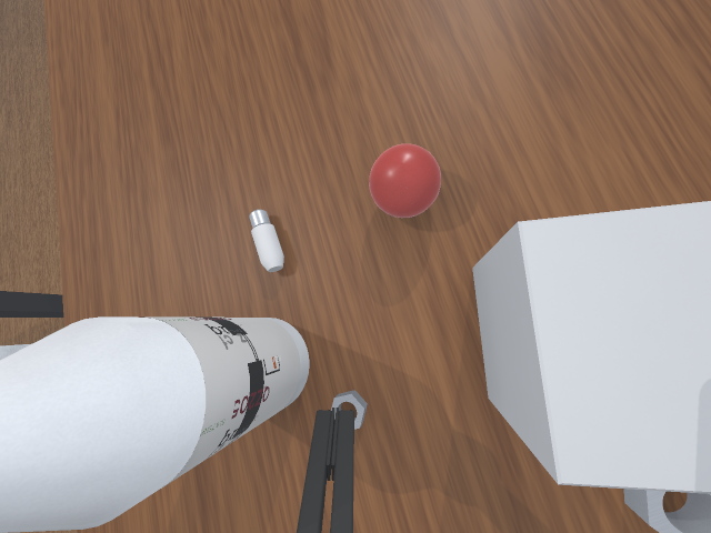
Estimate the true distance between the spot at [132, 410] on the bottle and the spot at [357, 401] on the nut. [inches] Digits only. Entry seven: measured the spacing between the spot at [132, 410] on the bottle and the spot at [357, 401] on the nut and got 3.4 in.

3.4

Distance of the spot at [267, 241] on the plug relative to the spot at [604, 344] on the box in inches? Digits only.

5.1

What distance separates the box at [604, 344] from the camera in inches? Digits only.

2.4

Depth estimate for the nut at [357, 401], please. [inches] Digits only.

5

